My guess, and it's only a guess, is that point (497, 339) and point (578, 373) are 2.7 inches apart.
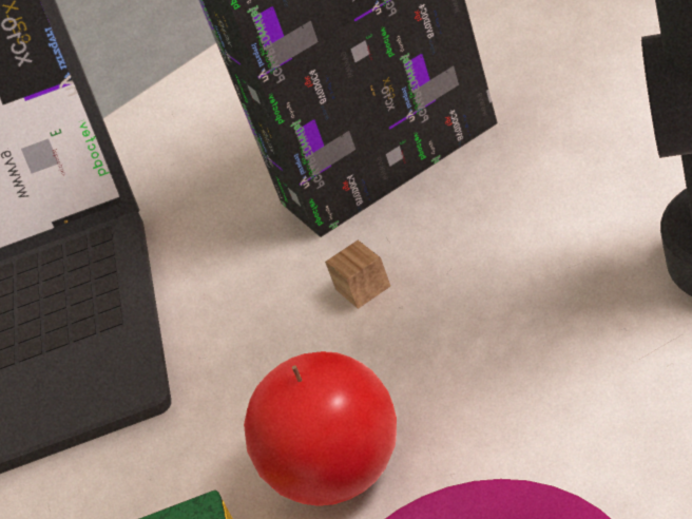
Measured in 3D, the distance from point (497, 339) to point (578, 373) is 2.3 inches.
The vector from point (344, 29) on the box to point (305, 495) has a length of 12 inches.
